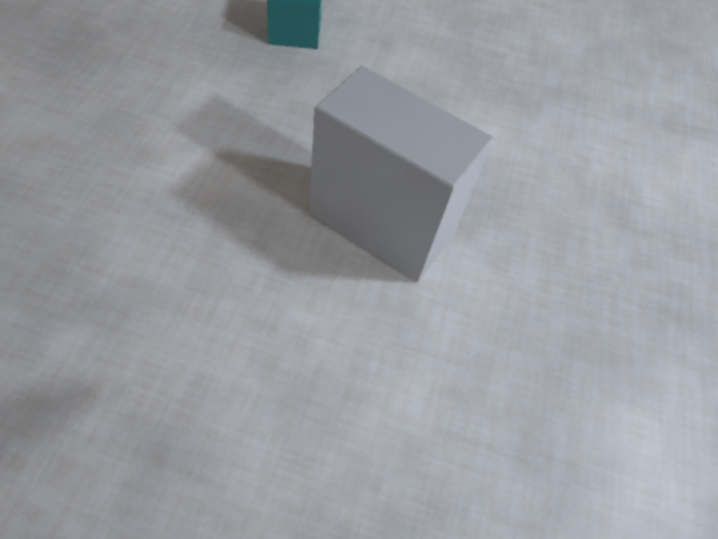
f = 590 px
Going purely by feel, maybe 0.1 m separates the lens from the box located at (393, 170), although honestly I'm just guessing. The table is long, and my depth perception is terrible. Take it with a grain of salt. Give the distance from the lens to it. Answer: ~0.235 m
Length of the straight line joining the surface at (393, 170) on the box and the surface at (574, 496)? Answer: ~0.149 m
